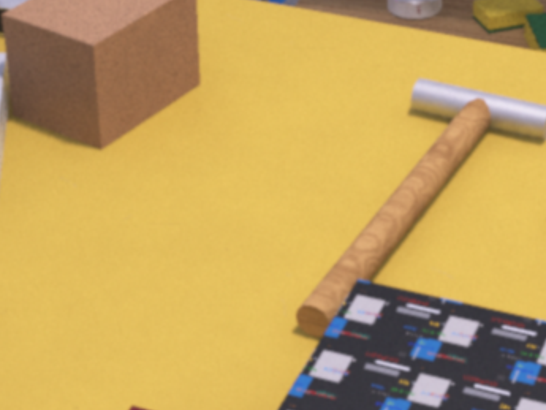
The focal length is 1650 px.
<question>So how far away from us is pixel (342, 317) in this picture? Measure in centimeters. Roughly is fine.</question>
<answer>about 103 cm</answer>
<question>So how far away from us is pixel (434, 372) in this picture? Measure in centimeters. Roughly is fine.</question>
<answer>about 99 cm</answer>
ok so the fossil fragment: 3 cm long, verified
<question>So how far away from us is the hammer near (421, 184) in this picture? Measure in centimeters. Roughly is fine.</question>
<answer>about 121 cm</answer>
